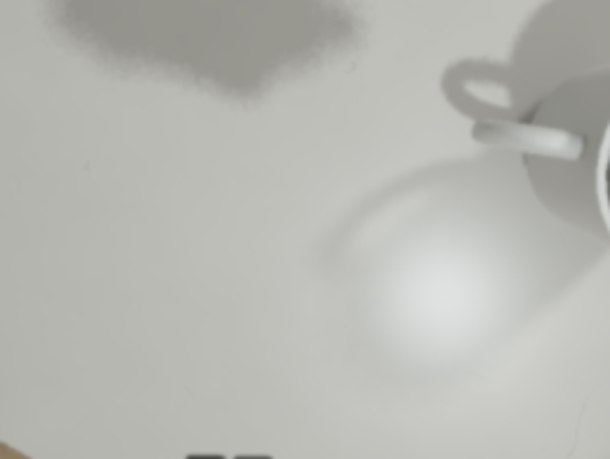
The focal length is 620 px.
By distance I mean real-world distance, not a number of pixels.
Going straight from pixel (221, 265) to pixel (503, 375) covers 161 mm.
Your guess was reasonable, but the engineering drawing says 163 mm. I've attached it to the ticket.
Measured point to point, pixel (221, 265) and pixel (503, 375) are 163 mm apart.
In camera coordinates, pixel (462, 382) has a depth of 326 mm.
